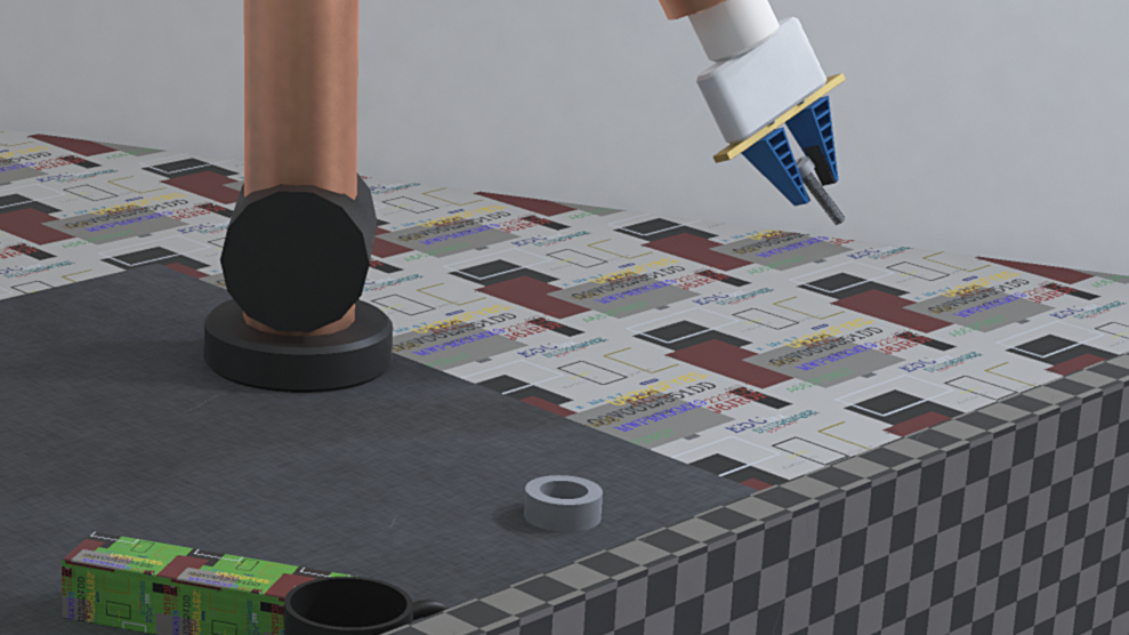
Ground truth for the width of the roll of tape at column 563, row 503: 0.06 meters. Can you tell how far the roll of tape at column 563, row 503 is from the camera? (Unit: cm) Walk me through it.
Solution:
Physical span = 6.0 cm, as given
Edge pixels: (525, 501), (601, 506)
Apparent span = √((601 − 525)² + (506 − 501)²) = 76 px
Focal length ≈ 2640 px
Depth = focal length × physical span / apparent span = 2640 × 6.0 / 76 = 208.4 cm
